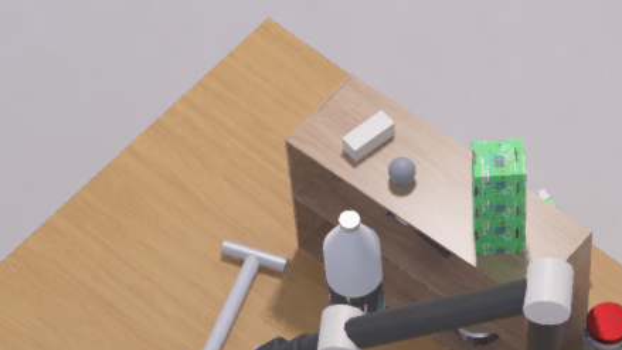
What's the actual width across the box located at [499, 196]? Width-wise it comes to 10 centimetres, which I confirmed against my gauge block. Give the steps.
Physical size = 10.0 cm (given)
So the width is 10.0 cm.
